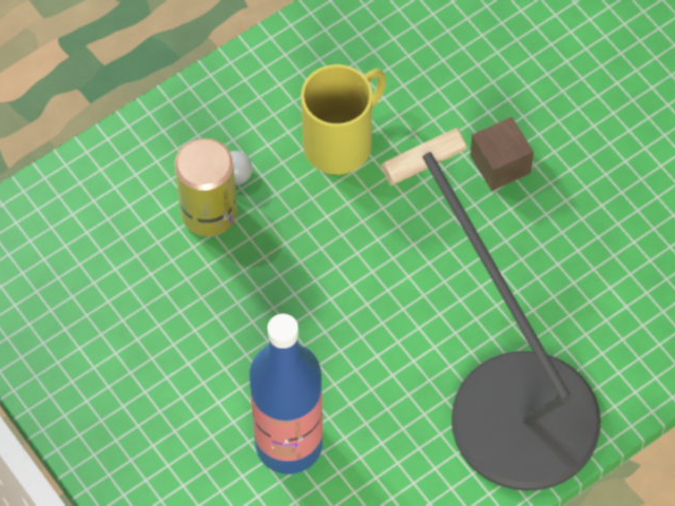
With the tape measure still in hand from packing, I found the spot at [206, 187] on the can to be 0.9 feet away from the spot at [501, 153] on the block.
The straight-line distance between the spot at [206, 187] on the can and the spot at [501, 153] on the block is 0.9 feet.
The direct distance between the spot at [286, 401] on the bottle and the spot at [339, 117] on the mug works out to 1.3 feet.
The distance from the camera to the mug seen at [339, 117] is 7.9 feet.
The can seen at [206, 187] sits 7.4 feet from the camera.
